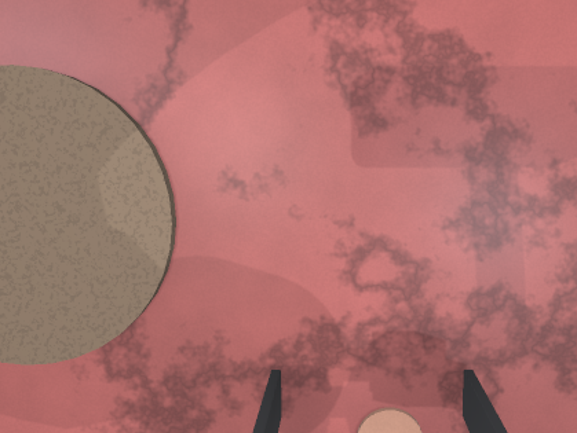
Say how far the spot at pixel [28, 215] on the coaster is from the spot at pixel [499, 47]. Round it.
Around 17 centimeters
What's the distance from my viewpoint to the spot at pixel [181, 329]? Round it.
Around 16 centimeters
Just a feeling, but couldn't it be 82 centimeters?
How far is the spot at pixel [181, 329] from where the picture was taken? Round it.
Around 16 centimeters
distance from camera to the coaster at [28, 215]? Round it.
Around 16 centimeters
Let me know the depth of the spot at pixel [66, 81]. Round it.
Around 15 centimeters
